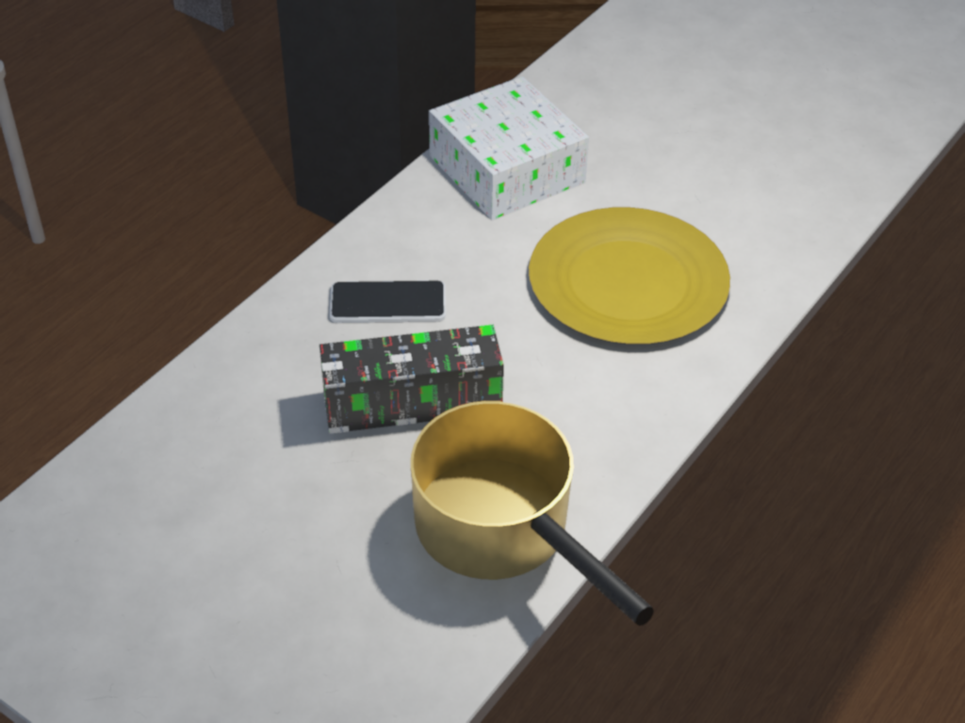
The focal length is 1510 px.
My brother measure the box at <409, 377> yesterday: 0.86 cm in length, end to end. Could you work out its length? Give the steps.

0.86 cm can't be right, so I'll go by the picture.
Distance from the camera ≈ 167.8 cm
Edge pixels: (324, 388), (503, 367)
Size in pixels = √((503 - 324)² + (388 - 367)²) = 180 px
Physical size = distance from the camera × size in pixels / focal length = 167.8 × 180 / 1510 = 20.0 cm
